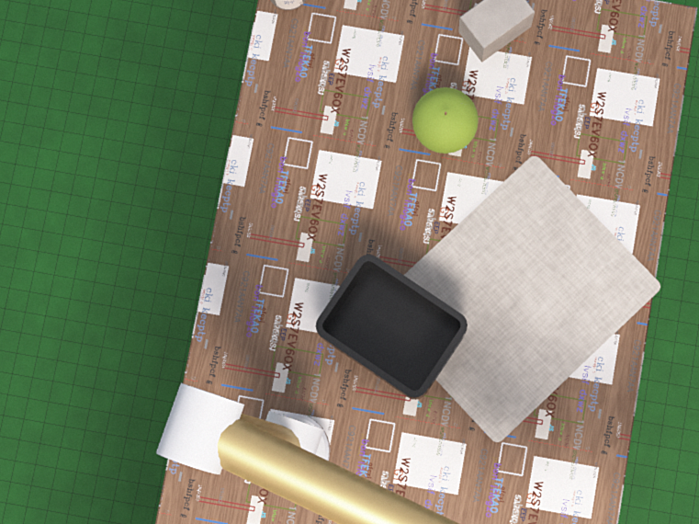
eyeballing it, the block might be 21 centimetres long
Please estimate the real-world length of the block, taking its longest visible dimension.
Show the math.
Depth ≈ 198.4 cm
Edges: (467, 42), (525, 0)
Size in pixels = √((525 - 467)² + (42 - 0)²) = 72 px
Focal length ≈ 1620 px
Actual size = depth × size in pixels / focal length = 198.4 × 72 / 1620 = 8.8 cm
